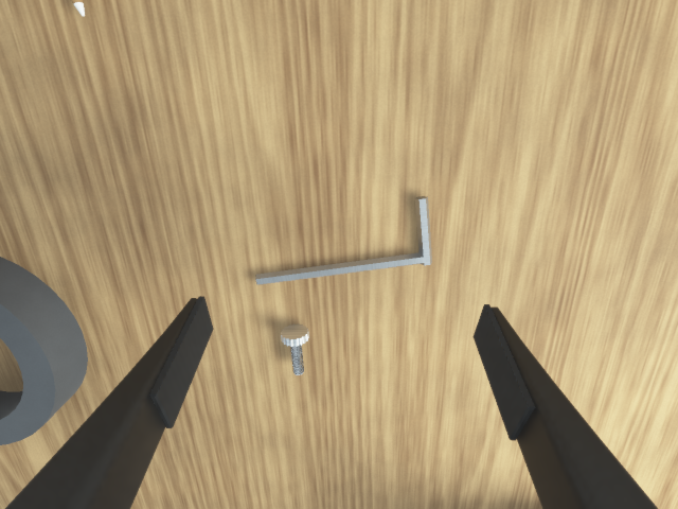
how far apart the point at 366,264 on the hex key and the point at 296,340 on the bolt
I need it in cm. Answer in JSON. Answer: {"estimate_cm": 5.1}
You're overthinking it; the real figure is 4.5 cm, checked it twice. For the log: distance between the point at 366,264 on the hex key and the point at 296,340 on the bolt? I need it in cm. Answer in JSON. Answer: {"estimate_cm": 4.5}
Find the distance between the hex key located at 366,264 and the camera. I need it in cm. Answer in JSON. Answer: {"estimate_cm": 15.1}
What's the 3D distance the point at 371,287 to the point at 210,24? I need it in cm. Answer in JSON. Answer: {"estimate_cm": 11.7}
